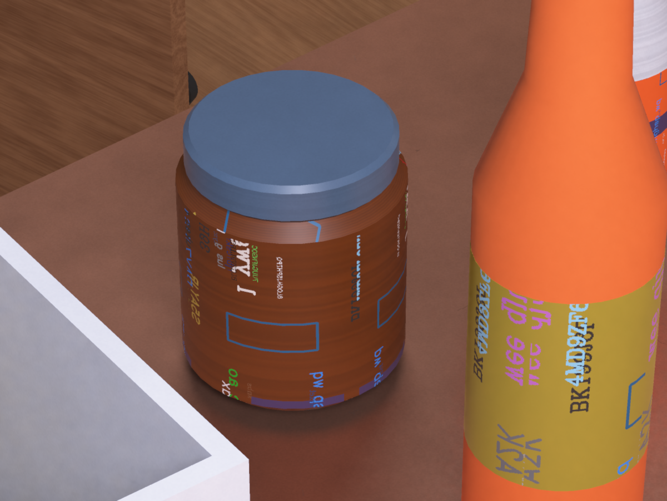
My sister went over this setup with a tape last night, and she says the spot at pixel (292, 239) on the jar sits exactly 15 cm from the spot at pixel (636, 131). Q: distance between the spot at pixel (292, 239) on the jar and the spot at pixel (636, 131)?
15 cm
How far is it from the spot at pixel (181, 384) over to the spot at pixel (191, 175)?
8.9 cm
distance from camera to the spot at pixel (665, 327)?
100.1 cm
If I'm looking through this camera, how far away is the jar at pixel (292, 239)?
91.1 cm
